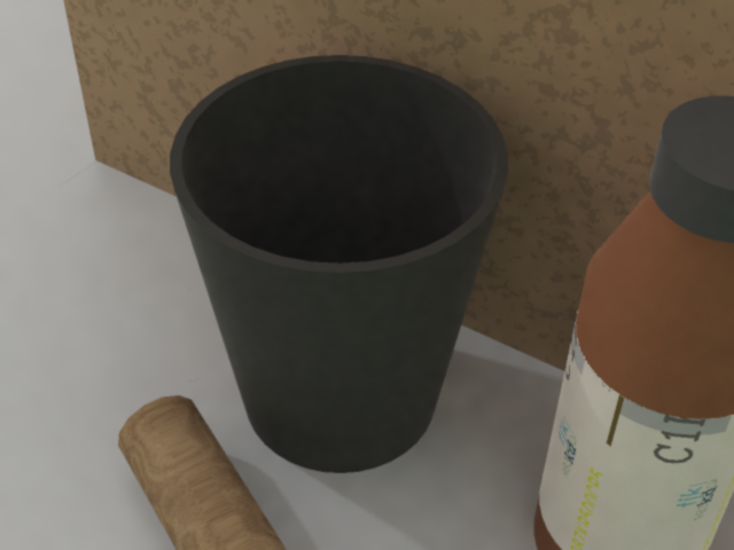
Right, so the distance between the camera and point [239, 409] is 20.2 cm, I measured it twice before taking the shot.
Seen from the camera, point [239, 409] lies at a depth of 20.2 cm.
